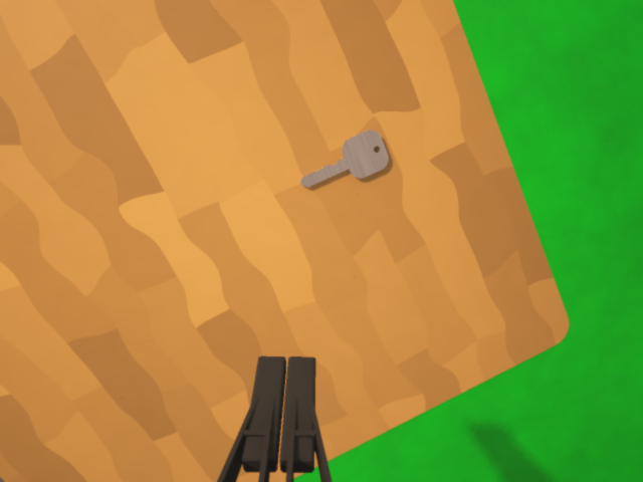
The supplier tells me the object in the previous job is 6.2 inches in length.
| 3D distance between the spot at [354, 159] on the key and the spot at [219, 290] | 4.8 inches |
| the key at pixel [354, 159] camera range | 9.3 inches |
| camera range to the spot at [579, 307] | 11 inches |
